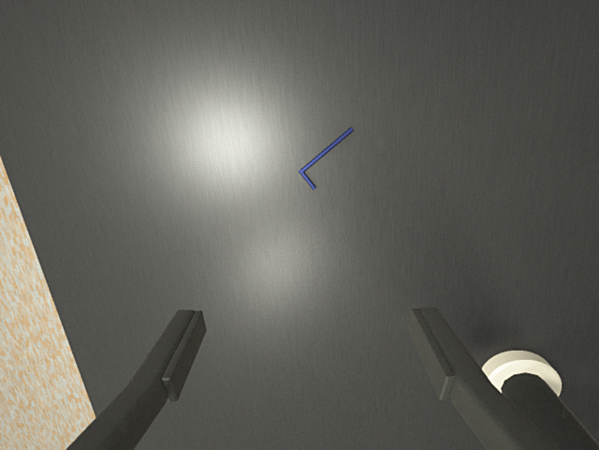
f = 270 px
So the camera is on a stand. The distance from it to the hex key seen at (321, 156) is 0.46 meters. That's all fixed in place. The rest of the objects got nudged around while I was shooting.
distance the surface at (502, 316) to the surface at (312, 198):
0.41 meters
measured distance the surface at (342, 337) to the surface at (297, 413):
0.24 meters
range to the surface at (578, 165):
0.41 meters
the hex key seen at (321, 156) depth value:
0.46 meters
